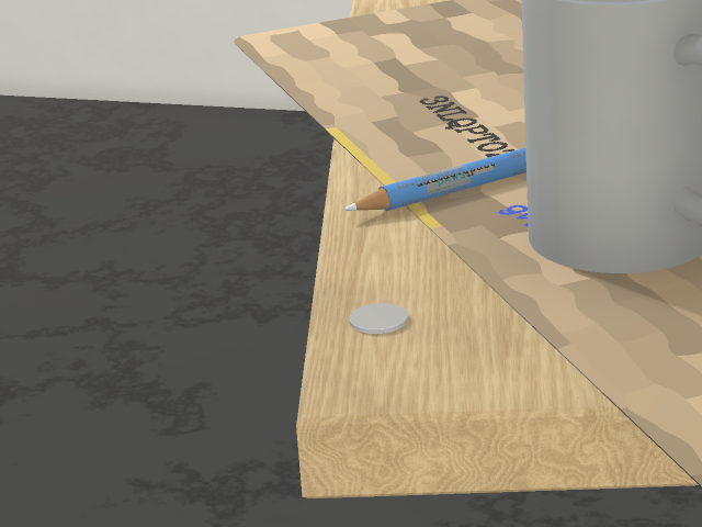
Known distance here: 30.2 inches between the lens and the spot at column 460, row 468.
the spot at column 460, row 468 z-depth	30.2 inches
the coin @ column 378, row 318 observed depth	32.7 inches
